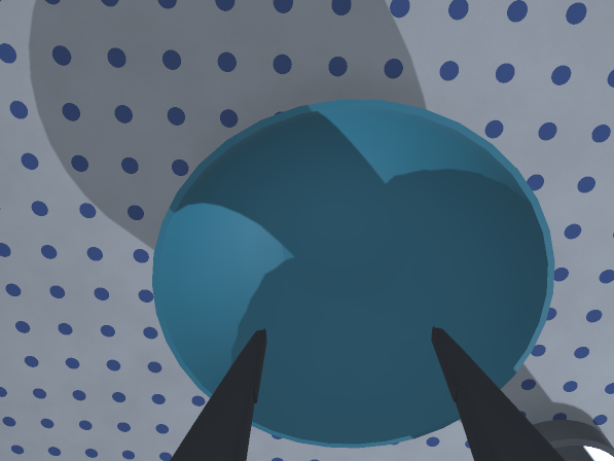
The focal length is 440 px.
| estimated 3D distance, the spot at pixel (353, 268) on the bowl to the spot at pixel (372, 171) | 6.4cm |
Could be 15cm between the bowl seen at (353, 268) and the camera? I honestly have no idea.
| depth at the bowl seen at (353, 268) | 27.9cm |
